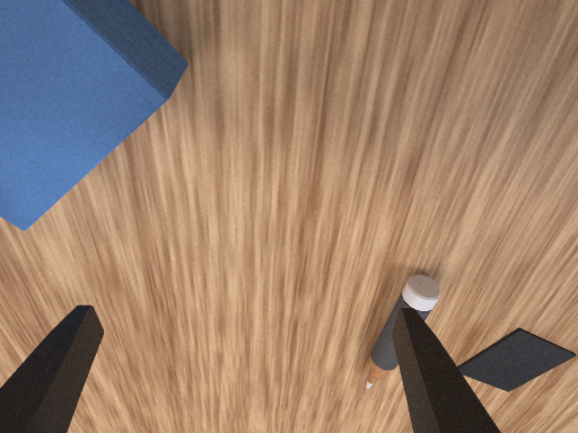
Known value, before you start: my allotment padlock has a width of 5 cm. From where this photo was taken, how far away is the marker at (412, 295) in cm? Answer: I'd estimate 22.1 cm.
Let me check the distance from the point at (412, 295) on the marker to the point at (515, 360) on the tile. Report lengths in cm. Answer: approx 12.7 cm
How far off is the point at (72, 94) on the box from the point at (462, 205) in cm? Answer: roughly 17.4 cm
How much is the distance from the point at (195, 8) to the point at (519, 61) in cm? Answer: The distance is about 12.4 cm.
